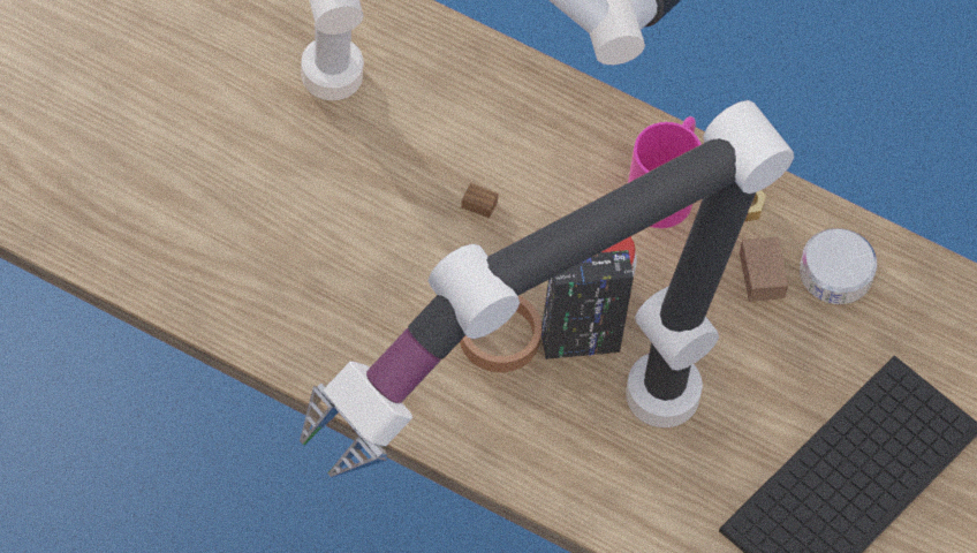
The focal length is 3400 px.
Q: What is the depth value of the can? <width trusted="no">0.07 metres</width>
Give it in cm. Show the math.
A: Real size ≈ 8.4 cm
Opposite edges: (802, 255), (874, 276)
Size in the image = √((874 - 802)² + (276 - 255)²) = 75 px
Distance from the camera = focal length · real size / size in the image = 3400 · 8.4 / 75 = 380.8 cm
